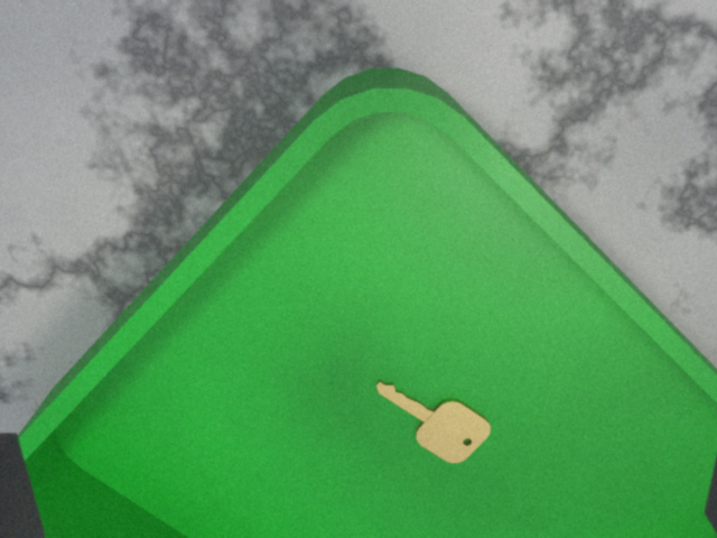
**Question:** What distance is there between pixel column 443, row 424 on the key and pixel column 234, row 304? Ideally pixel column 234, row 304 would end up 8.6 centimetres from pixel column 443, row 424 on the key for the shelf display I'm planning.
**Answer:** 10.2 centimetres

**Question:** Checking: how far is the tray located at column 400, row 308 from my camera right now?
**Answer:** 28.2 centimetres

